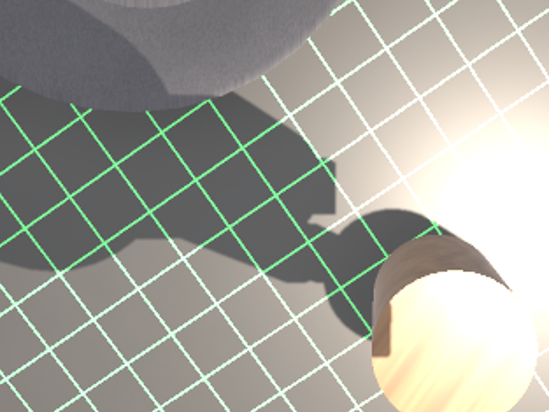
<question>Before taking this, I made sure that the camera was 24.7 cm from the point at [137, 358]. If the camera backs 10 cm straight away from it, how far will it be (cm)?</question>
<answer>34.7 cm</answer>
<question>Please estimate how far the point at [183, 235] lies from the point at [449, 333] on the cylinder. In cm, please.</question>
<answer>11.6 cm</answer>
